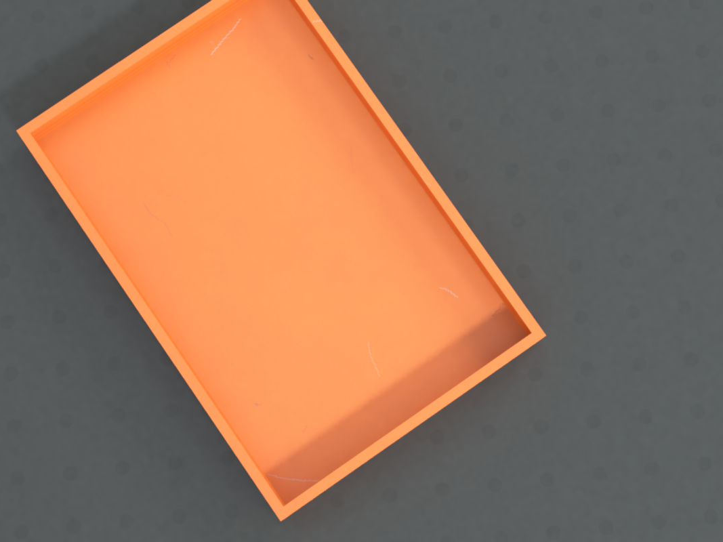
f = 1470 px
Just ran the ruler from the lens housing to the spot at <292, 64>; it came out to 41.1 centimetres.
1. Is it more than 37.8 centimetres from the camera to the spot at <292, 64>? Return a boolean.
true
